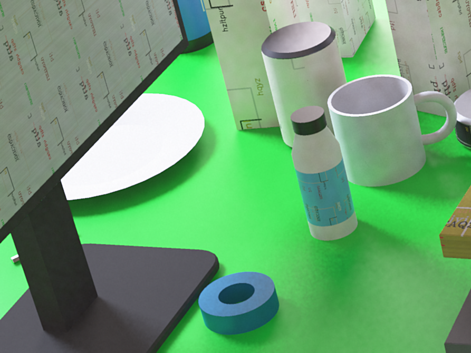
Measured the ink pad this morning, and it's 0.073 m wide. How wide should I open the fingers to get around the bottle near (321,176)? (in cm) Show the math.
Distance from the camera ≈ 153.8 cm
Opposite edges: (297, 178), (344, 167)
Size in pixels = √((344 − 297)² + (178 − 167)²) = 48 px
Focal length ≈ 1740 px
Real size = distance from the camera × size in pixels / focal length = 153.8 × 48 / 1740 = 4.2 cm
